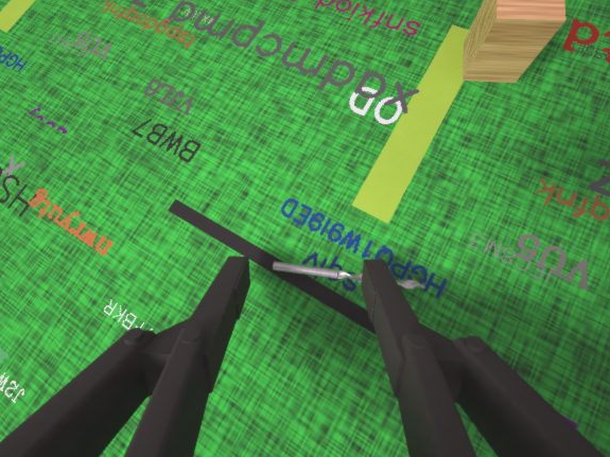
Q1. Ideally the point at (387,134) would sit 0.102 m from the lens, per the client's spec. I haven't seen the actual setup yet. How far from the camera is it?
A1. approx. 0.148 m

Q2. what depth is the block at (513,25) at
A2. approx. 0.117 m

